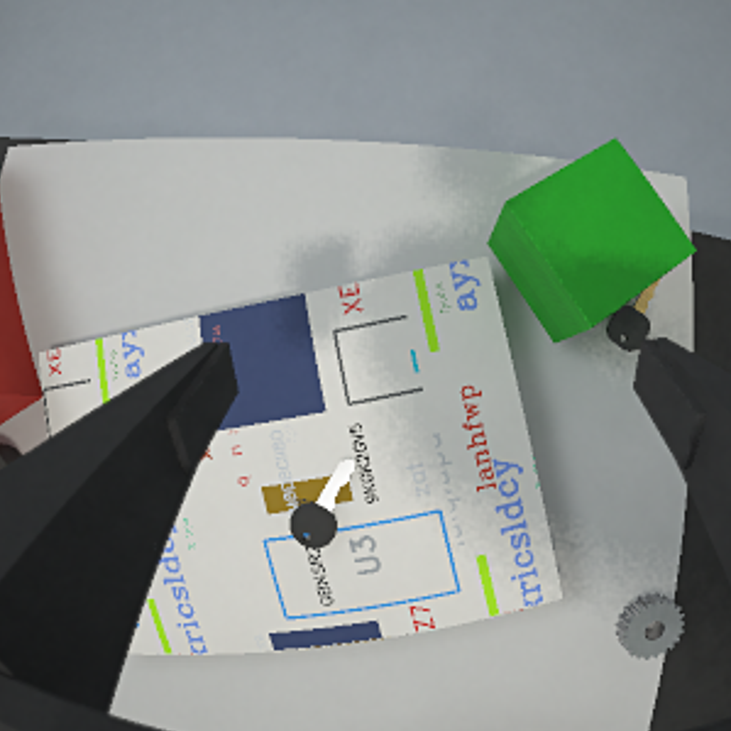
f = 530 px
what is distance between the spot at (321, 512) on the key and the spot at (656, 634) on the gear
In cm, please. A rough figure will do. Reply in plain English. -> It comes to 18 centimetres.
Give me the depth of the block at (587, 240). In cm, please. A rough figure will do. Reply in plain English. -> About 18 centimetres from the camera.
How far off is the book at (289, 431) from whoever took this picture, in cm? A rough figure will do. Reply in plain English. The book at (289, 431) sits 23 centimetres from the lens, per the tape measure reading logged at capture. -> According to the information above, 23 centimetres.
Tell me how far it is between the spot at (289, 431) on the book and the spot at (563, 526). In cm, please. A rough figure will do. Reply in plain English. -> Straight line: 13 centimetres.
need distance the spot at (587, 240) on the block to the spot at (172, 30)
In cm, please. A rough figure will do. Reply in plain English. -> Straight line: 153 centimetres.
